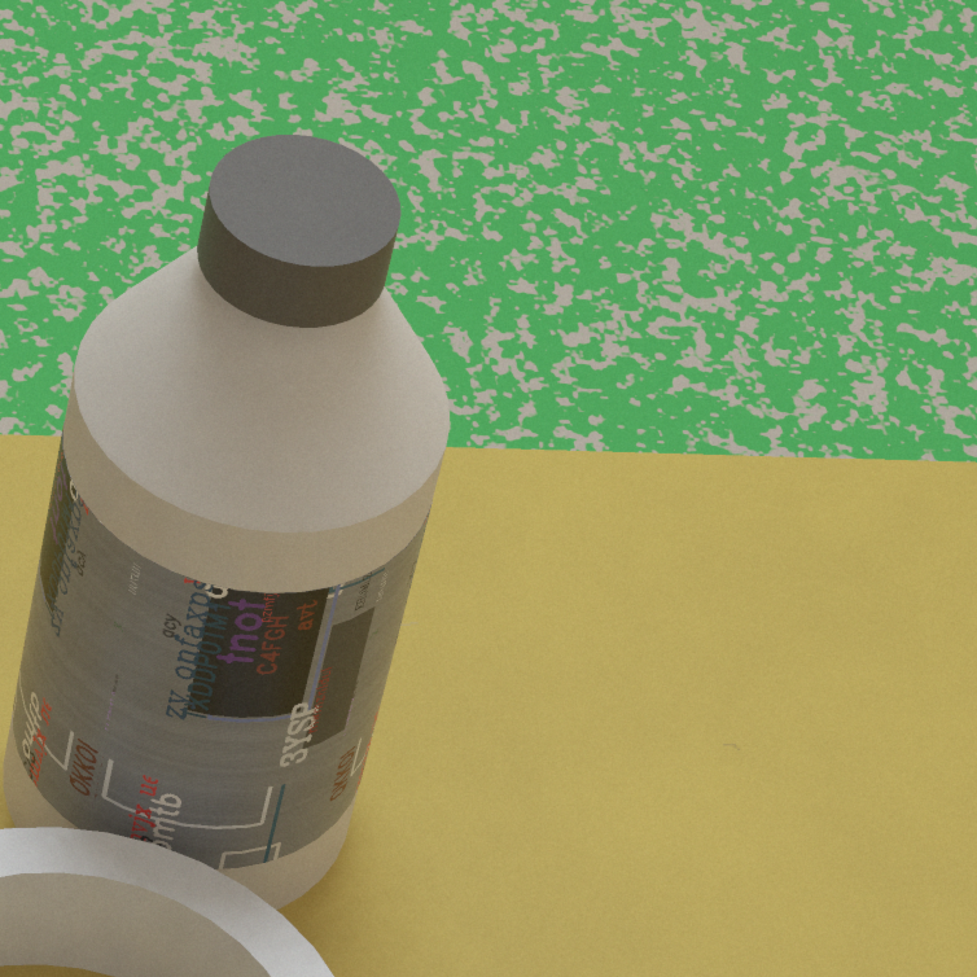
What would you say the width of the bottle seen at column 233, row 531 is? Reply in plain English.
60 mm

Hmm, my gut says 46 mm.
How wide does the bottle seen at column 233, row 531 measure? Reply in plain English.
Looks like 60 mm.

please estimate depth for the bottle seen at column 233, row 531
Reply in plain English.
Roughly 786 mm from the viewpoint.

